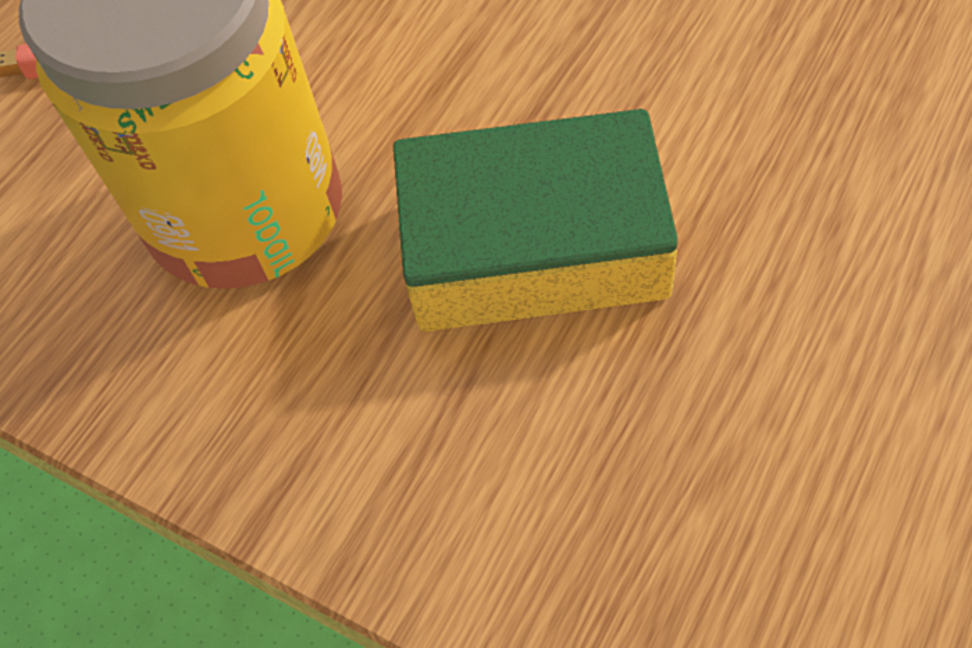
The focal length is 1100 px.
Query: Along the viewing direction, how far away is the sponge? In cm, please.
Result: 36.4 centimeters.
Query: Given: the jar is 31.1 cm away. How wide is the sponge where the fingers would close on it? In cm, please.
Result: 9 centimeters.
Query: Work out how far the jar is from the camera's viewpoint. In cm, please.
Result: 31.1 centimeters.
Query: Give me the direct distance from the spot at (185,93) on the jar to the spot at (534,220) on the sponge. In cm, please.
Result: 11.6 centimeters.
